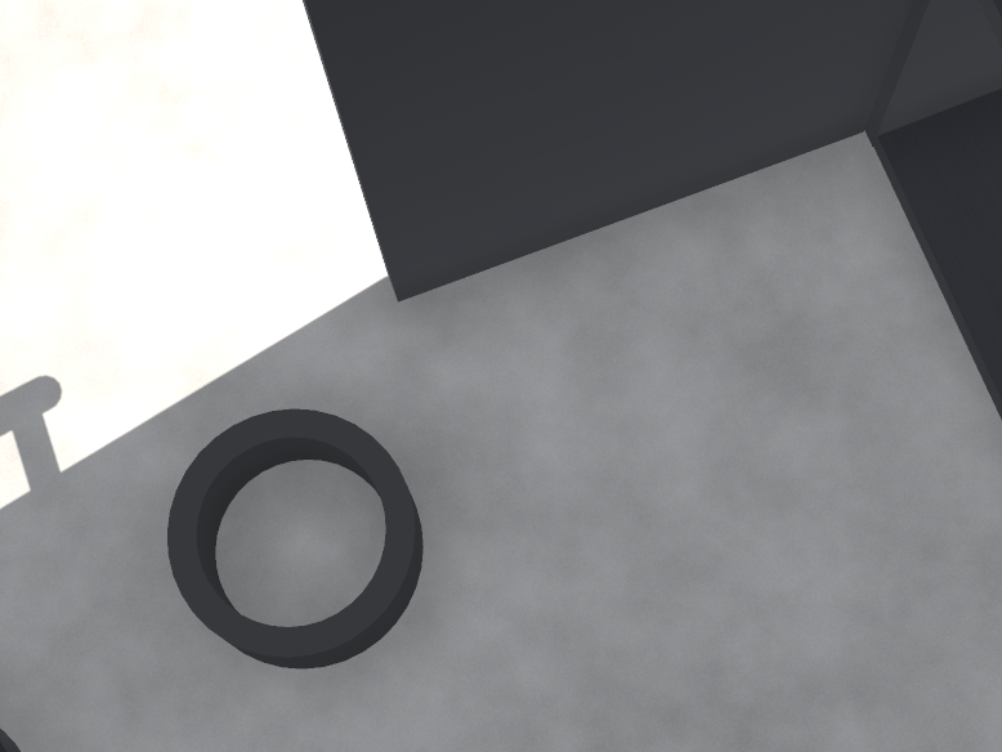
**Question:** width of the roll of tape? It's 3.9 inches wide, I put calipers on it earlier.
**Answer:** 3.9 inches

